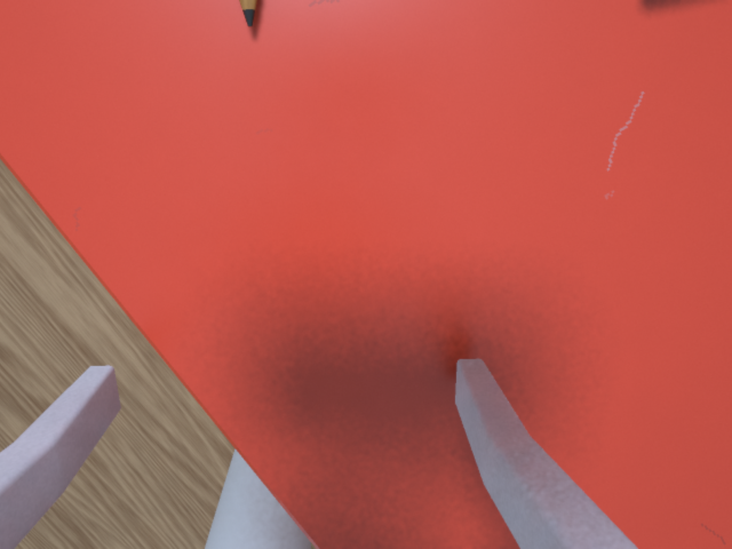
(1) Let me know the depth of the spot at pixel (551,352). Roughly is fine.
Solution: Around 14 centimeters.
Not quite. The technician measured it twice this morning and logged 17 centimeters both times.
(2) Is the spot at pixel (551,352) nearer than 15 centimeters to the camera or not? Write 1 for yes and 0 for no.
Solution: 0
